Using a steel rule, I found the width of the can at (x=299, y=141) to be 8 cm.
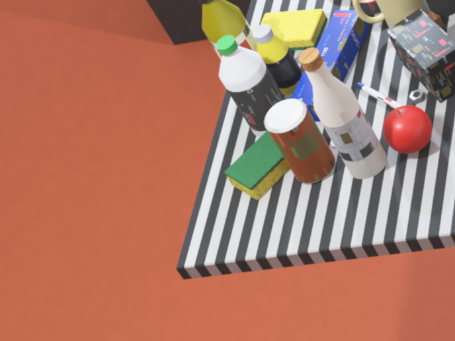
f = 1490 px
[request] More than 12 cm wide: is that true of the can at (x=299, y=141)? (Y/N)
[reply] N
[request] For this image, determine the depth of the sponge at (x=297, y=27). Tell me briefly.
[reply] Depth: 305 cm.
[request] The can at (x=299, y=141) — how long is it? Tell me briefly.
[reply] It's 17 cm long.
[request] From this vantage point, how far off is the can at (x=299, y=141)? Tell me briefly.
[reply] That's 268 cm.
